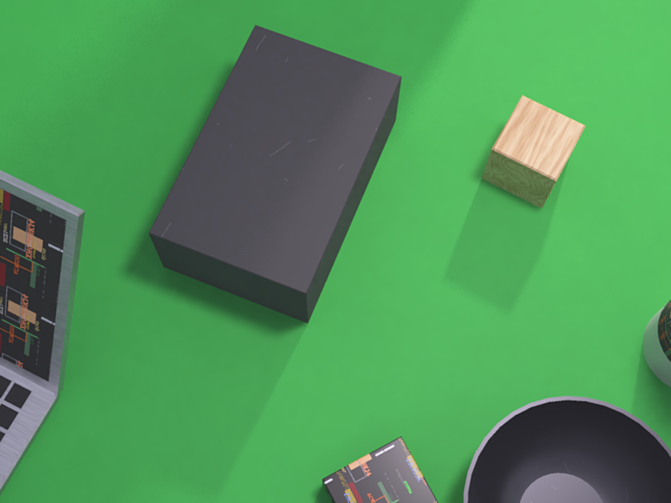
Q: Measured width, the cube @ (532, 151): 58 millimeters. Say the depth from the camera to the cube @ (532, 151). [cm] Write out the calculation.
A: Physical span ≈ 5.8 cm (your figure)
Edge pixels: (500, 135), (563, 167)
Apparent span = √((563 − 500)² + (167 − 135)²) = 71 px
Focal length ≈ 990 px
Distance from the camera = focal length × physical span / apparent span = 990 × 5.8 / 71 = 80.9 cm
